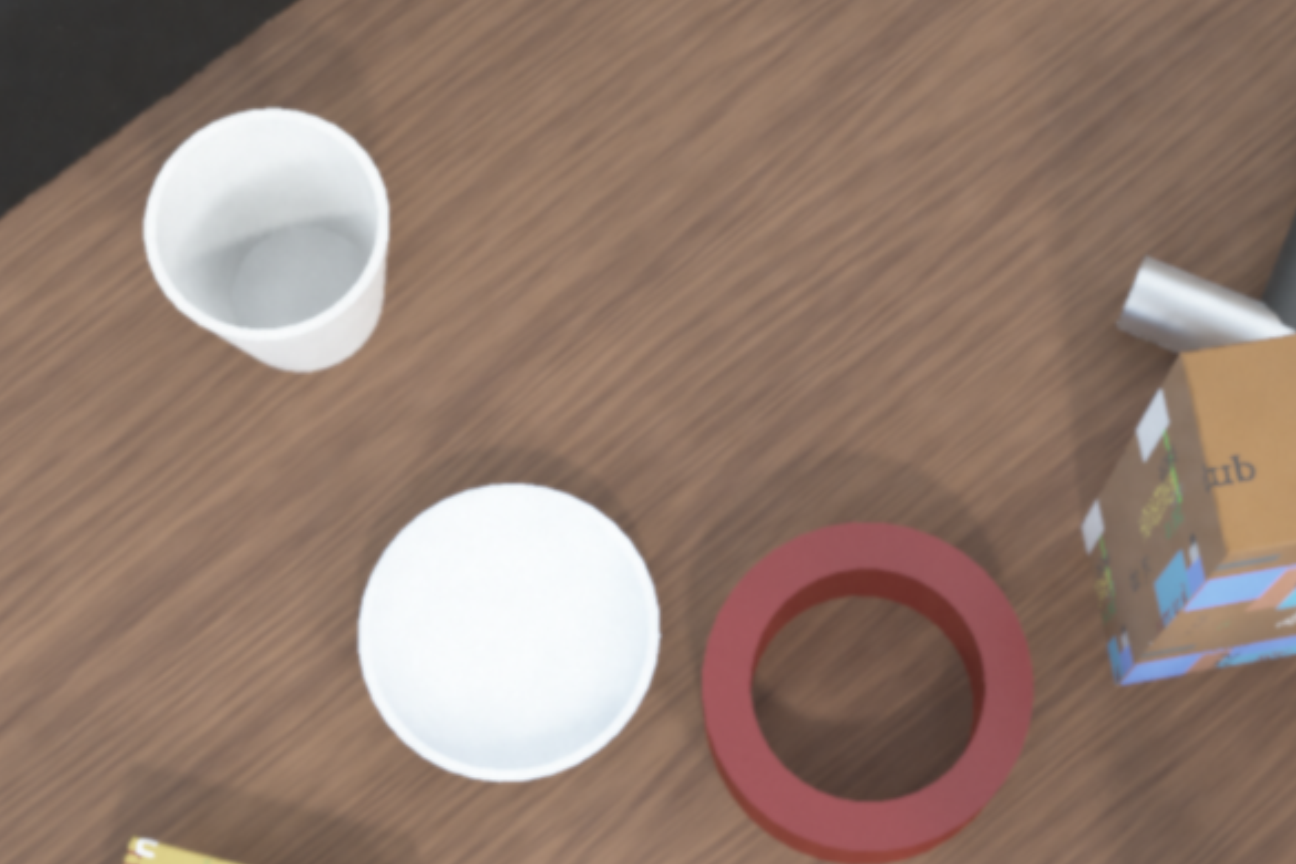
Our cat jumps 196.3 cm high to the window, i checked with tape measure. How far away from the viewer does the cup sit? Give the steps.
Real size ≈ 8.2 cm
Edge pixels: (147, 241), (386, 241)
Apparent size = 386 - 147 = 239 px
Focal length ≈ 2720 px
Distance from the camera = focal length · real size / apparent size = 2720 · 8.2 / 239 = 93.3 cm
